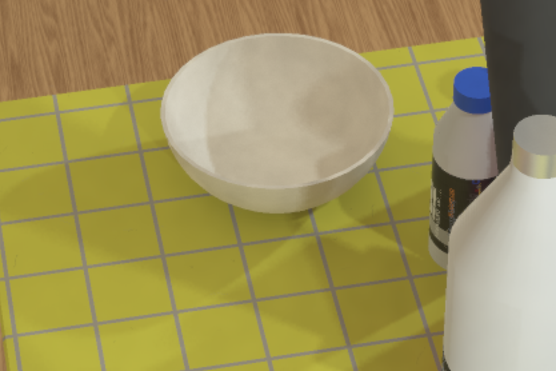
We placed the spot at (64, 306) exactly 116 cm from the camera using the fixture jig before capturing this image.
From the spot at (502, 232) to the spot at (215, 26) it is 152 cm.
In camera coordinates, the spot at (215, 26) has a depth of 240 cm.
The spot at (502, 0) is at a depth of 93 cm.
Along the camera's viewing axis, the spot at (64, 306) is 116 cm out.
